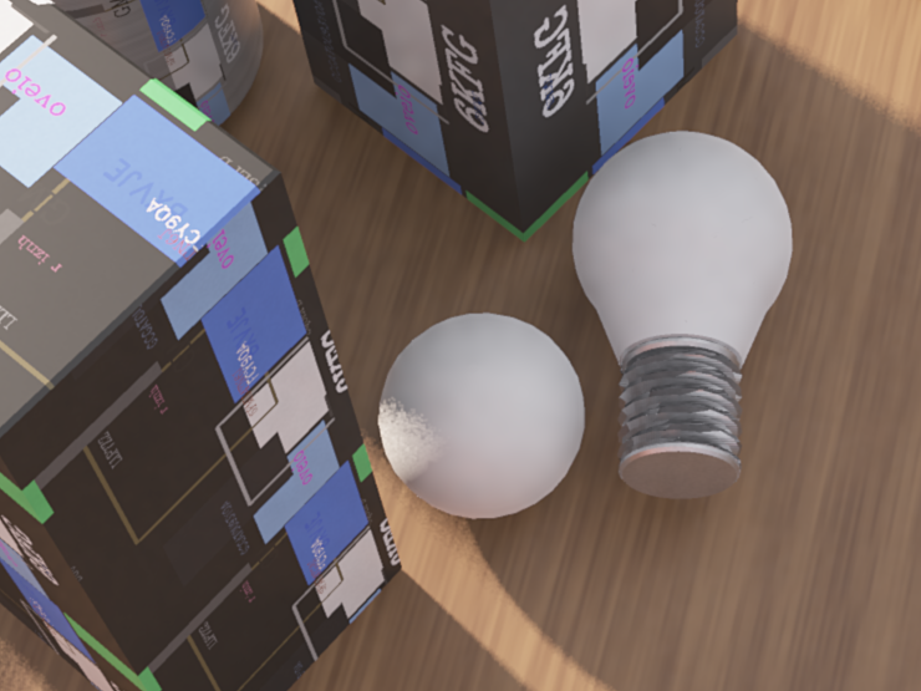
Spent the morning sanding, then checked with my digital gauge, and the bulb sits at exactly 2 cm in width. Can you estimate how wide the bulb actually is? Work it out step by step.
Physical size = 2.0 cm (from the question)
So the width is 2.0 cm.
